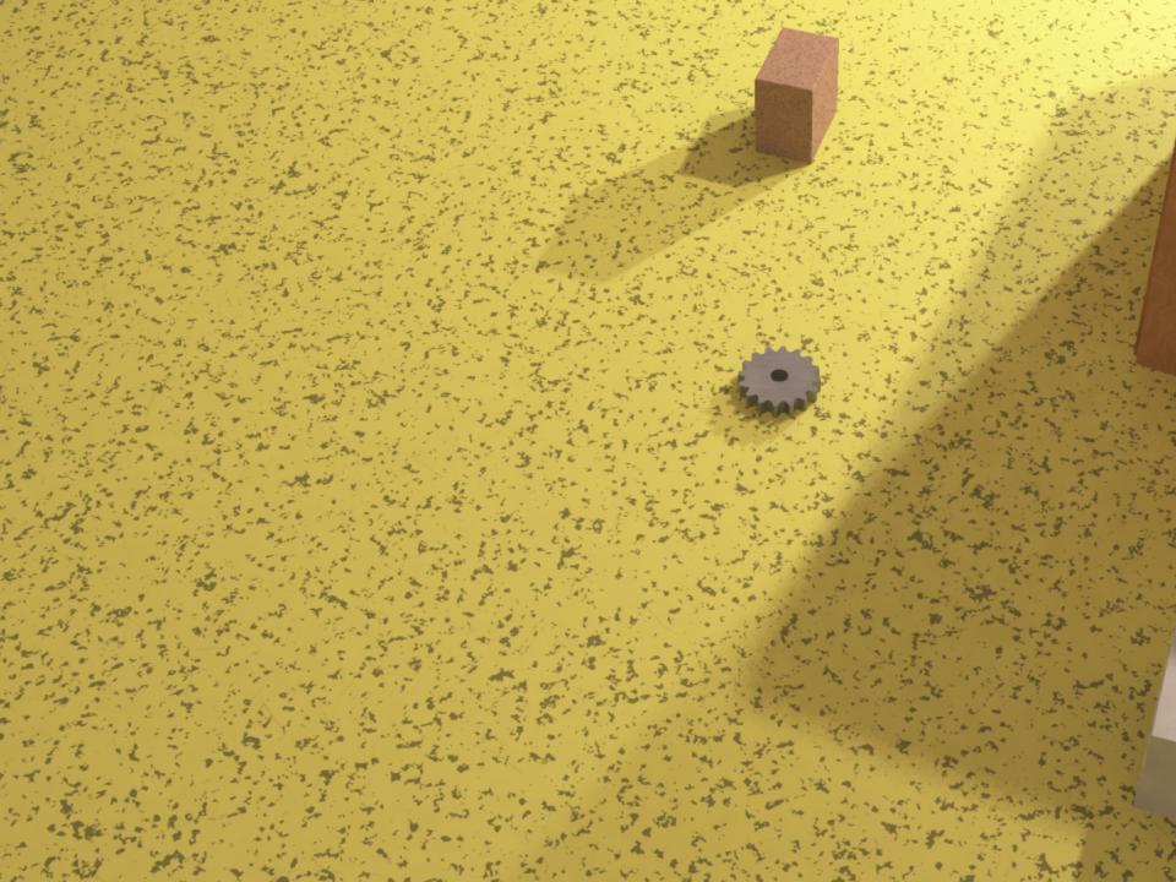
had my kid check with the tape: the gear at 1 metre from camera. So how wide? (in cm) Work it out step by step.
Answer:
Distance ≈ 100.0 cm, as given
Edge pixels: (739, 384), (820, 378)
Apparent span = √((820 − 739)² + (384 − 378)²) = 81 px
Focal length ≈ 1960 px
True span = distance × apparent span / focal length = 100.0 × 81 / 1960 = 4.1 cm
